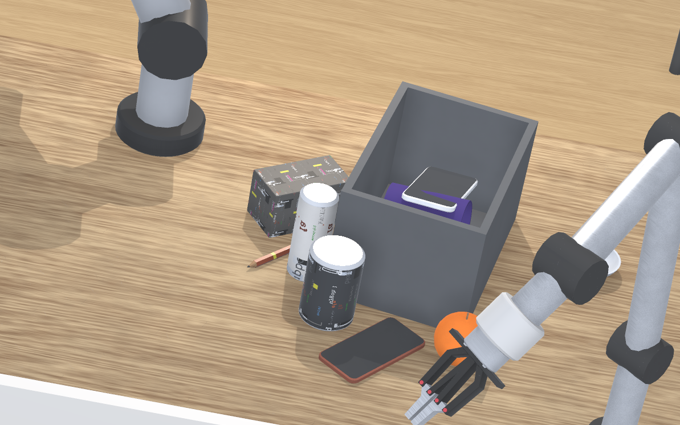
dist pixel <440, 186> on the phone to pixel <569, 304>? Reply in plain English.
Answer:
Roughly 0.24 m in a straight line.
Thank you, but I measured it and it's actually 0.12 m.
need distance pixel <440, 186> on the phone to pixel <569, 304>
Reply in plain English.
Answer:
According to the information above, 0.12 m.
